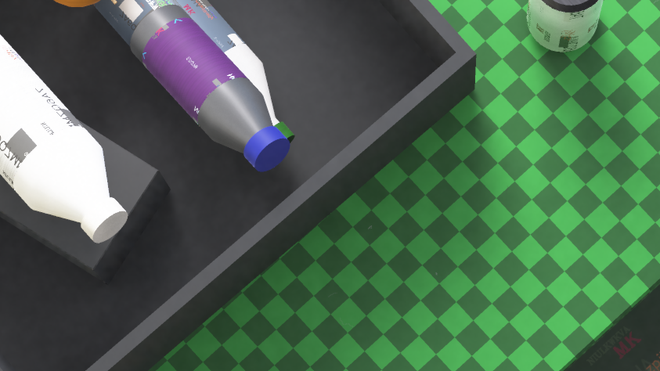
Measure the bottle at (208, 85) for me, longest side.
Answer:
0.14 m.
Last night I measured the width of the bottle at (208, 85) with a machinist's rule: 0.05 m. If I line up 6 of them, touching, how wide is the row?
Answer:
0.3 m.
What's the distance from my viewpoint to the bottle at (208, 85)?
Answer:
1.94 m.
